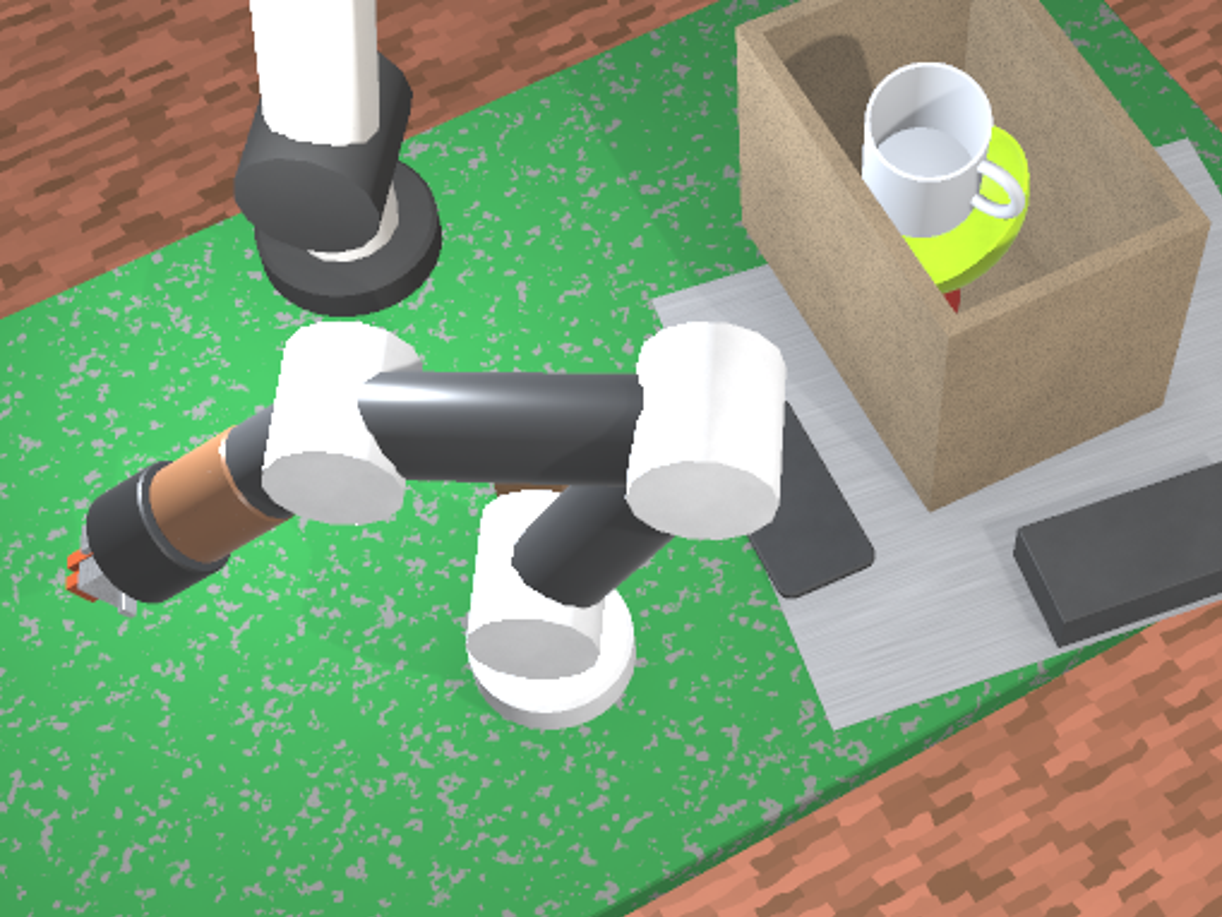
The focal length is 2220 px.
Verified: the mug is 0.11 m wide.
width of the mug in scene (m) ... 0.11
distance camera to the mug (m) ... 1.84
